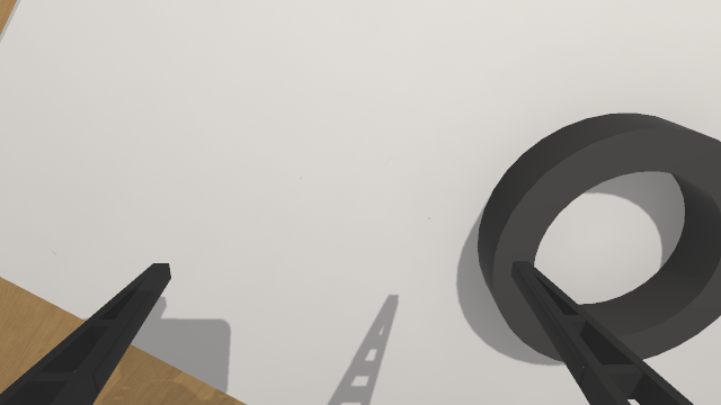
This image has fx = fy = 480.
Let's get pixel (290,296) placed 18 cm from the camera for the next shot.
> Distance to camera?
Around 22.3 cm.
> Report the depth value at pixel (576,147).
Around 17.7 cm.
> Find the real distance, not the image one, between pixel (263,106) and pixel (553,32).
Around 11.4 cm.
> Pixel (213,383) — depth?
Around 24.2 cm.
